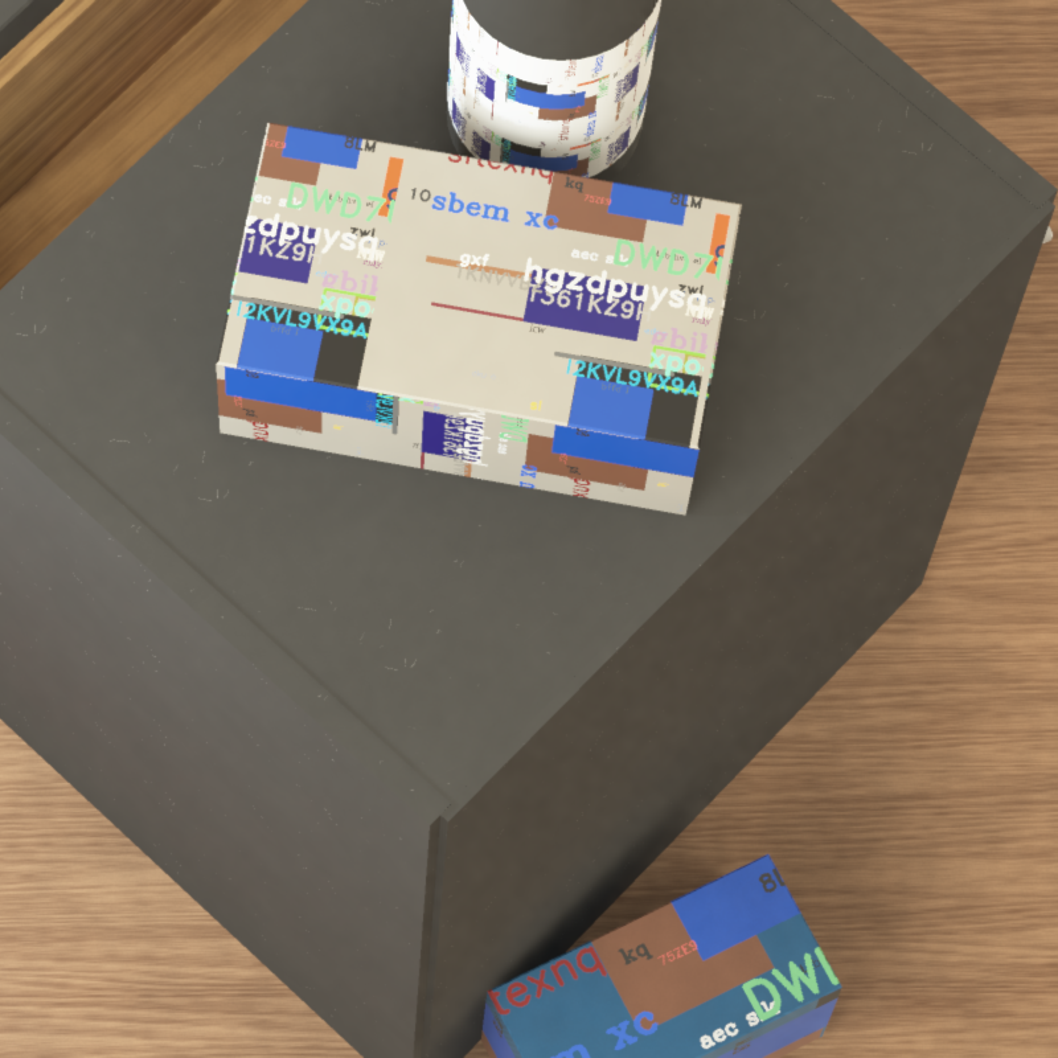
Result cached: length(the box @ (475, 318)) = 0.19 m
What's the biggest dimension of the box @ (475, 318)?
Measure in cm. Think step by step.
Real size ≈ 19.0 cm (as stated)
No estimate is needed, so the answer is 19.0 cm.
